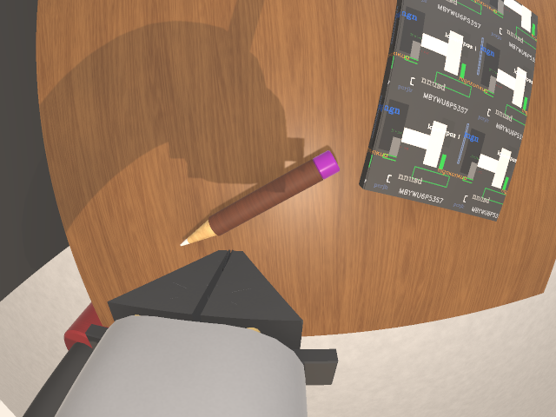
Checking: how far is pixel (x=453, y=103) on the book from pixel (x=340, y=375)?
approx 139.9 centimetres
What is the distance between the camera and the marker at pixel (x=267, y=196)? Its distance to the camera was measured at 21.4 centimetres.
The depth is 21.4 centimetres.
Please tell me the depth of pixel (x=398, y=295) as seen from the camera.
Depth: 26.2 centimetres.
